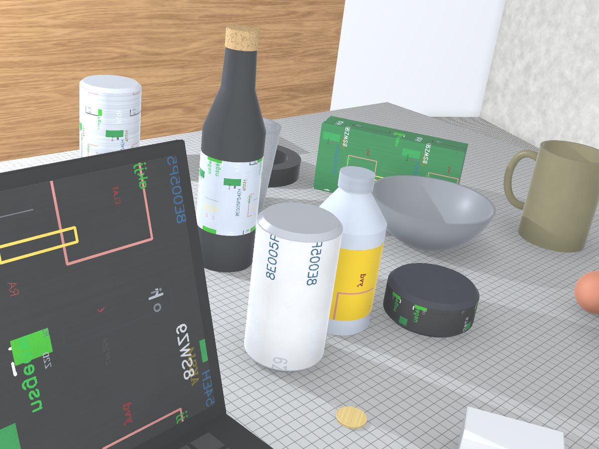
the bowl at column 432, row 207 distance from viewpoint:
894 mm
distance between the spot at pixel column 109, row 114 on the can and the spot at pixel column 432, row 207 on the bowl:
405 mm
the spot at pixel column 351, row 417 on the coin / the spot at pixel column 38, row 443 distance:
226 mm
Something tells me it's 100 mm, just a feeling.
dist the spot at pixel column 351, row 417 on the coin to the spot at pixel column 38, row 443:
226 mm
